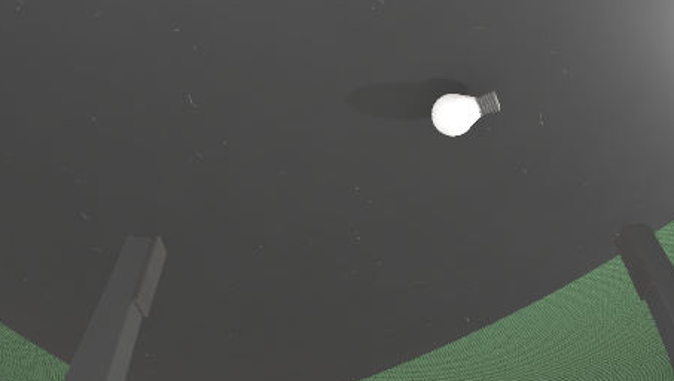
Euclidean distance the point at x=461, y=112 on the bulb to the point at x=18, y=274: 0.62 meters
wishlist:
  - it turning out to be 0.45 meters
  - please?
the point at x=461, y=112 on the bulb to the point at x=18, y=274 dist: 0.62 meters
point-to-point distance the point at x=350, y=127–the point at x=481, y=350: 1.86 meters
